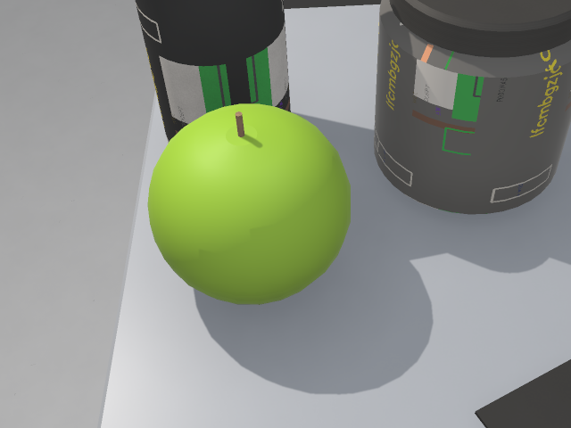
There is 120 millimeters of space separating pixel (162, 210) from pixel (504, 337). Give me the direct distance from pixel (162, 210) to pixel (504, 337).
120 millimeters.
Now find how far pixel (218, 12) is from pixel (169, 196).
63 millimeters.
